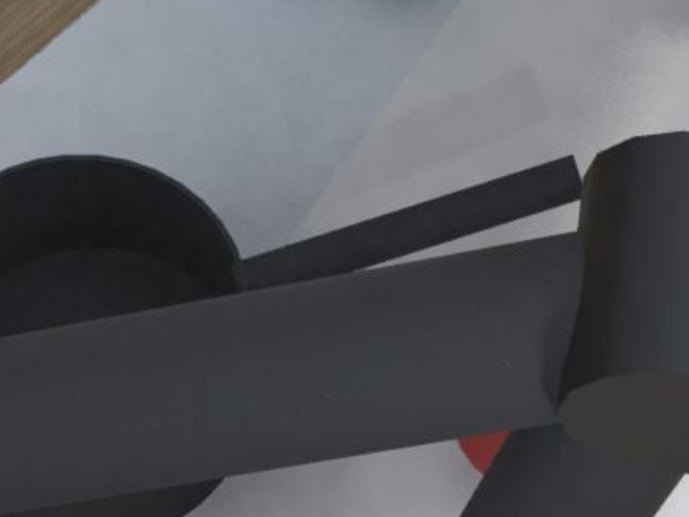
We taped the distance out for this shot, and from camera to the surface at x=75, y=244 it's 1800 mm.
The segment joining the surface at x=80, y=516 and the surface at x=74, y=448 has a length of 579 mm.
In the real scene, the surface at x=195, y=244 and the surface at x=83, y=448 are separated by 637 mm, point to point.
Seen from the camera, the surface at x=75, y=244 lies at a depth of 1800 mm.
